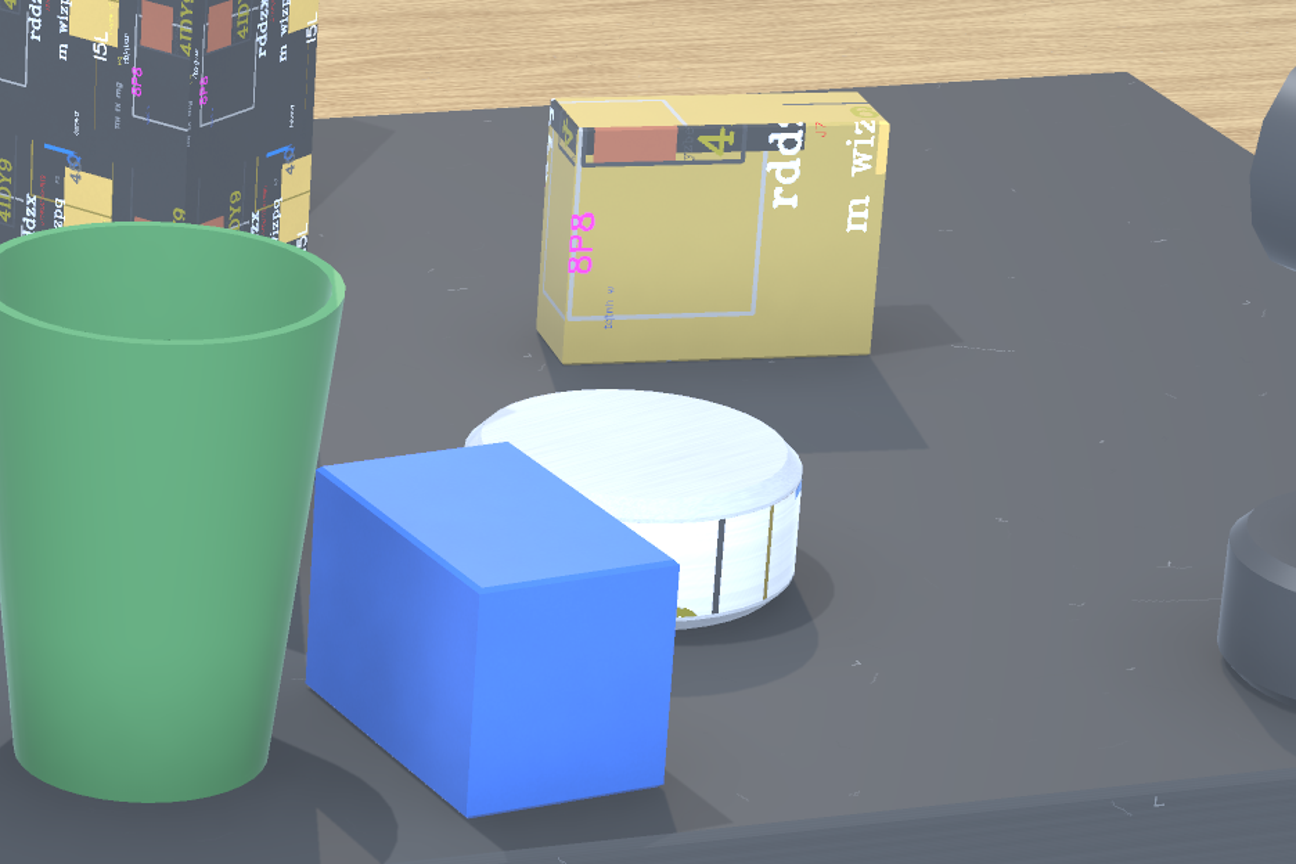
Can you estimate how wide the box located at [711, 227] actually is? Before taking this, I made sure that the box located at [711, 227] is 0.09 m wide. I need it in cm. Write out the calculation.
Actual size = 9.0 cm (from the question)
So the width is 9.0 cm.
